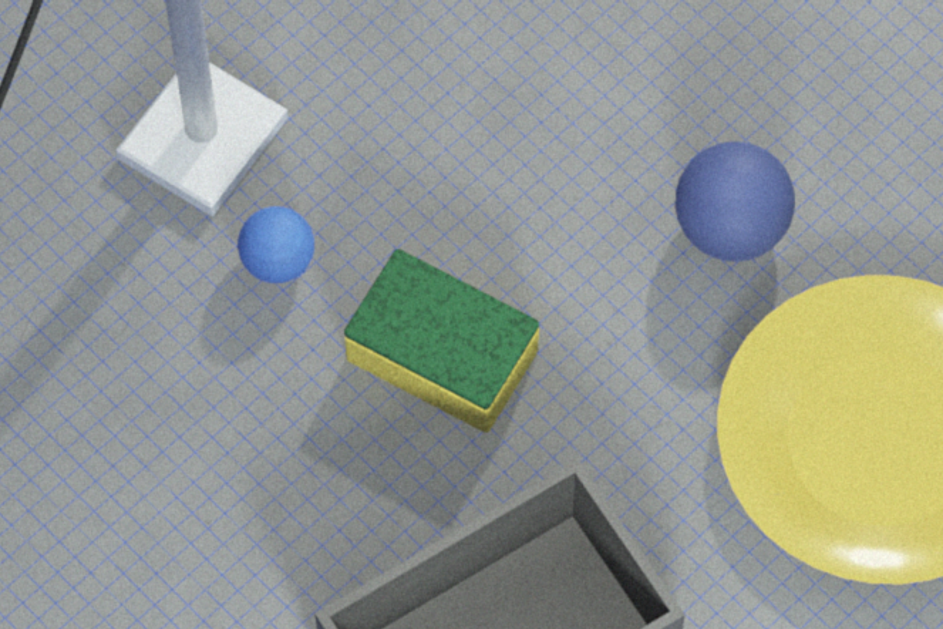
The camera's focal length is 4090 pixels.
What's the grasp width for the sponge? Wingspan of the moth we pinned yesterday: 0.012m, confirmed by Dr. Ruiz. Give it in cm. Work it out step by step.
Depth ~ 224.4 cm
Endpoints: (412, 395), (470, 285)
Size in the image = sqrt((470 - 412)**2 + (395 - 285)**2) = 124 px
Actual size = depth * size in the image / focal length = 224.4 * 124 / 4090 = 6.8 cm
